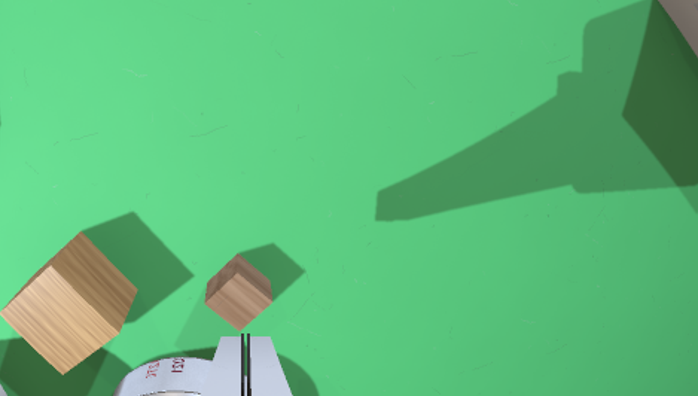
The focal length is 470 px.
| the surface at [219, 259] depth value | 19.7 cm |
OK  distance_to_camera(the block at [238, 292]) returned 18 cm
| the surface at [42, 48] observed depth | 15.2 cm |
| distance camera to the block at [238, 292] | 18 cm |
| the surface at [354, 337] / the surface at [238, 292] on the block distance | 7 cm |
